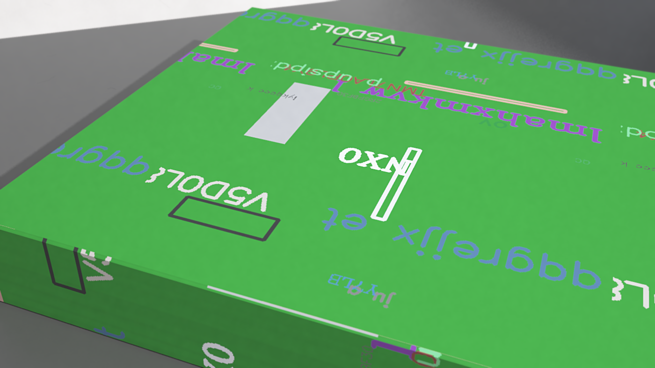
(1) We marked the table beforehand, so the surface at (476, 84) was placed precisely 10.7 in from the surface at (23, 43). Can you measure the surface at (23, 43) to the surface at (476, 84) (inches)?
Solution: 10.7 in.
